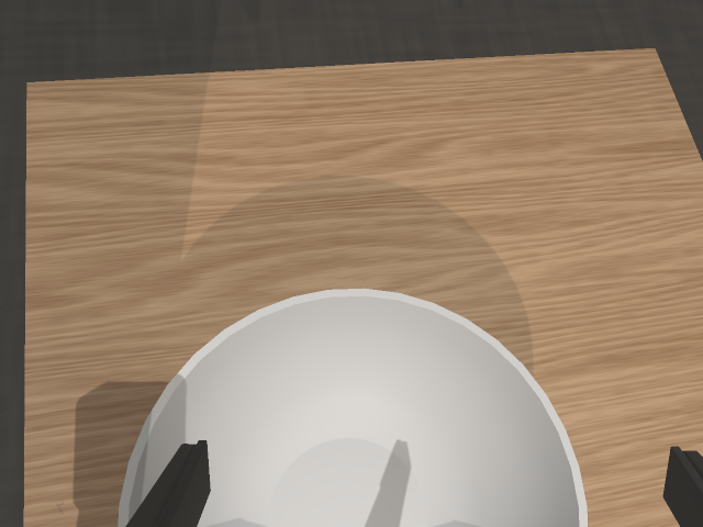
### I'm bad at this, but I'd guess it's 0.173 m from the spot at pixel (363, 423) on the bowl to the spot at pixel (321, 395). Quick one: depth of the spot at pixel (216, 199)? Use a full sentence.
Relative to the camera, the spot at pixel (216, 199) sits at a depth of 0.331 m.

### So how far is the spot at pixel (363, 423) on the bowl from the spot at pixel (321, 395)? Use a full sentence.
The distance from the spot at pixel (363, 423) on the bowl to the spot at pixel (321, 395) is 0.021 m.

